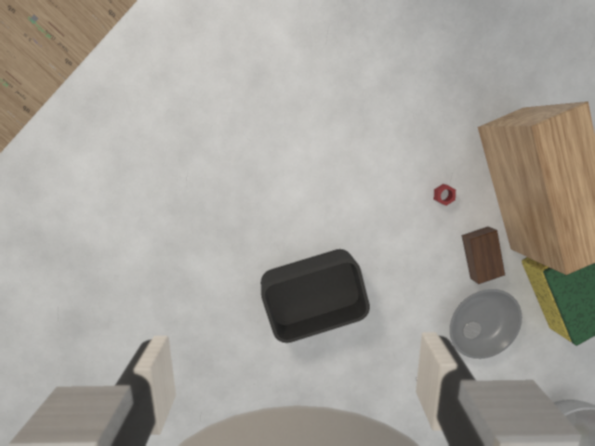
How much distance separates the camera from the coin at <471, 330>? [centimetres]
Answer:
43.3
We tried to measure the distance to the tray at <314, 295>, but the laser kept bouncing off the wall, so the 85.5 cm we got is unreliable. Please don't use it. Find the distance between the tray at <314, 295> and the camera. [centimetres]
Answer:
40.6
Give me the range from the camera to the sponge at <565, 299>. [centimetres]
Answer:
39.7
